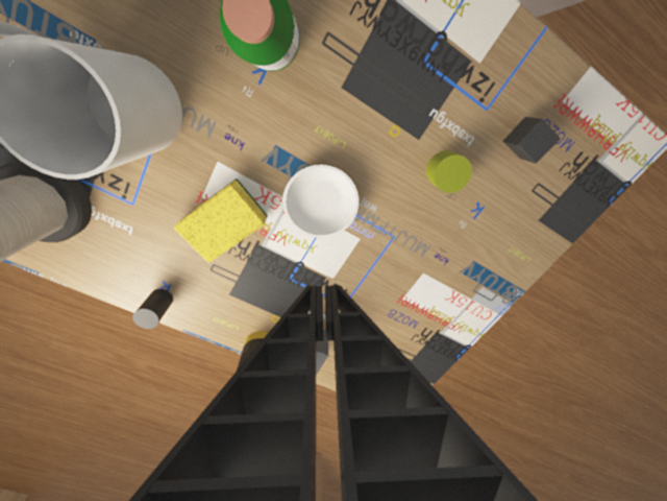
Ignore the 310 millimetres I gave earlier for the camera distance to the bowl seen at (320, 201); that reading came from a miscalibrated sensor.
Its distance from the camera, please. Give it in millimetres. 371
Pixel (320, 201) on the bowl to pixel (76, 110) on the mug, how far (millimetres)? 247
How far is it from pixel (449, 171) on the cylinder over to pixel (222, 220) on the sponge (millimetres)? 248
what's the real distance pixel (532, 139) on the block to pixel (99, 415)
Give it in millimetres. 2327
